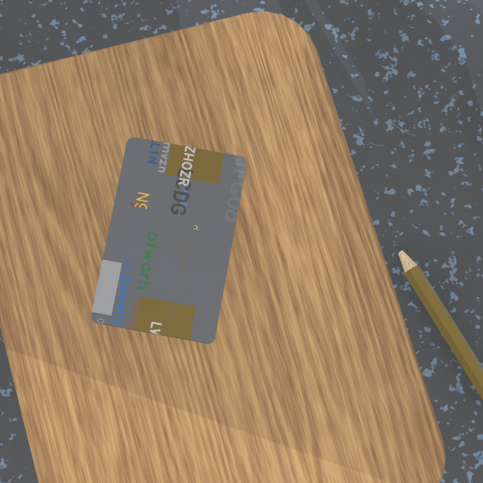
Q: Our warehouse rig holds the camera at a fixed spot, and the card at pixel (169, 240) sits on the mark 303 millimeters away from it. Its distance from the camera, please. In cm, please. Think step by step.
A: Distance from the camera = 30.3 cm (as stated)
Answer: 30.3 cm
